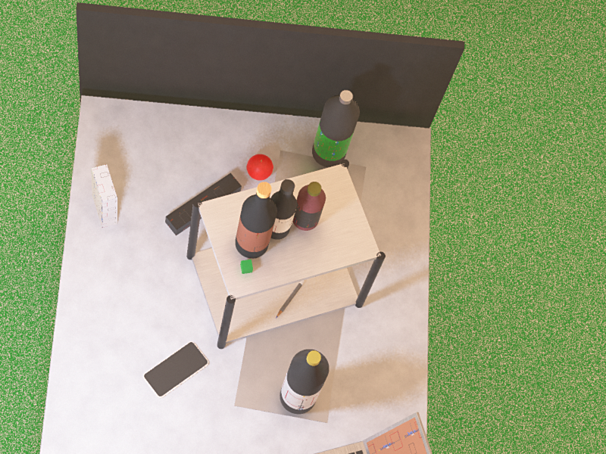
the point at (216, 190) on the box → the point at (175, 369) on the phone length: 47 cm
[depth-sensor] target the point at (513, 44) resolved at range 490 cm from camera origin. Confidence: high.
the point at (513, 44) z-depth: 490 cm
